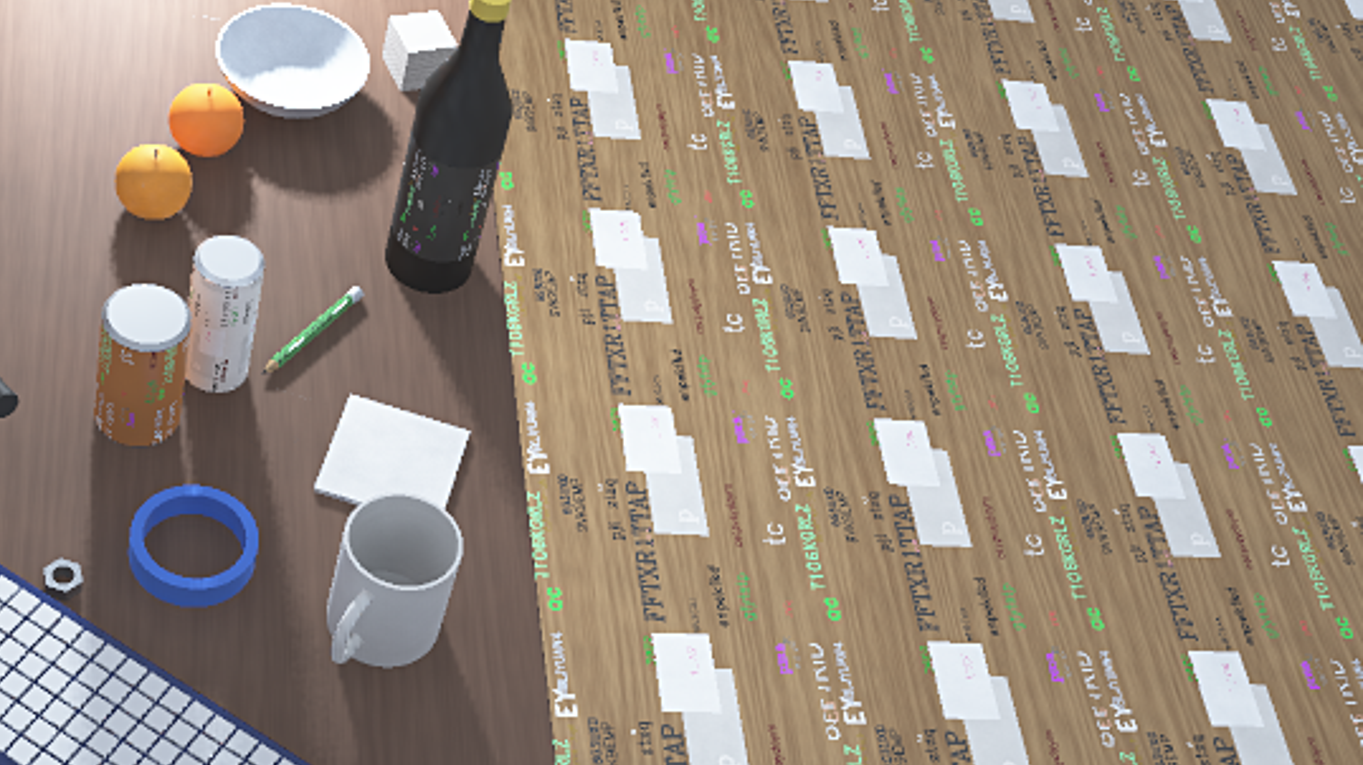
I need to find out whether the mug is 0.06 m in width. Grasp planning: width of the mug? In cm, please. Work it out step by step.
Distance from the camera ≈ 157.2 cm
Endpoints: (335, 569), (446, 595)
Size in pixels = √((446 − 335)² + (595 − 569)²) = 114 px
Focal length ≈ 2210 px
True size = distance from the camera × size in pixels / focal length = 157.2 × 114 / 2210 = 8.1 cm
